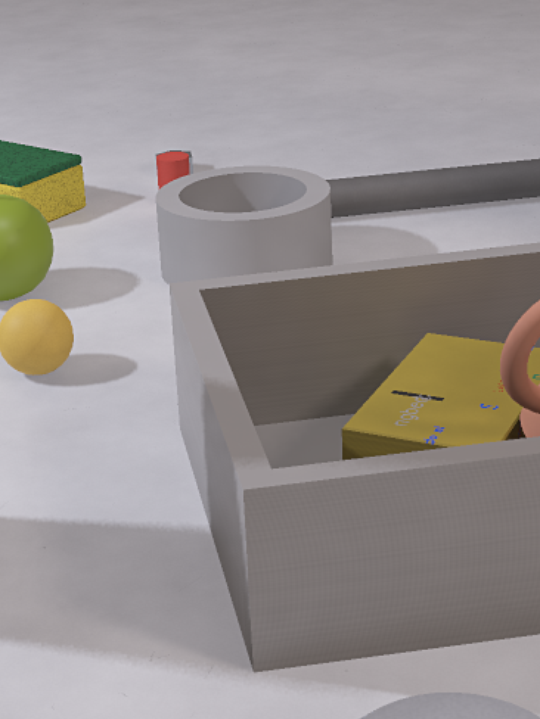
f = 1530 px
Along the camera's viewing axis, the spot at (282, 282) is 699 millimeters out.
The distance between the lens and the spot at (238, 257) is 869 millimeters.
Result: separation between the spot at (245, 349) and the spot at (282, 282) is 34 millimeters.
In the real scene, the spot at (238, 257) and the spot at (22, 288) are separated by 117 millimeters, point to point.
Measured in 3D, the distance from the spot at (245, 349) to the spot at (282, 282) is 34 millimeters.
